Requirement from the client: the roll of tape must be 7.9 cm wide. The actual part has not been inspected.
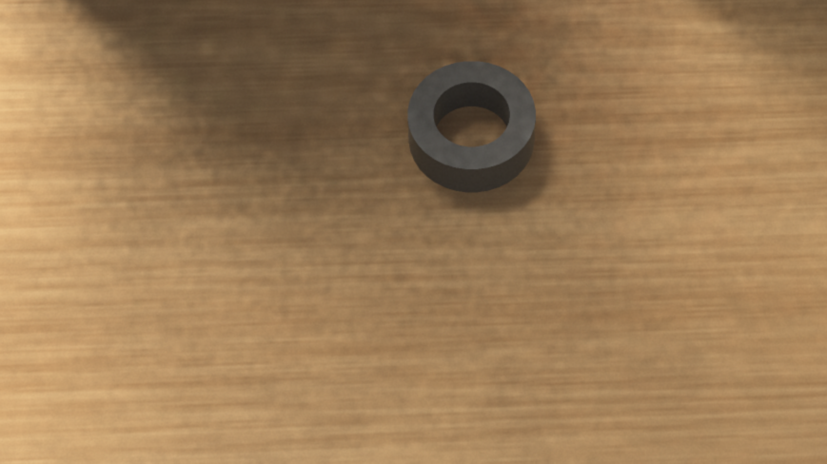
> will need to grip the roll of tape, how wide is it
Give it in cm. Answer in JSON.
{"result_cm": 5.2}
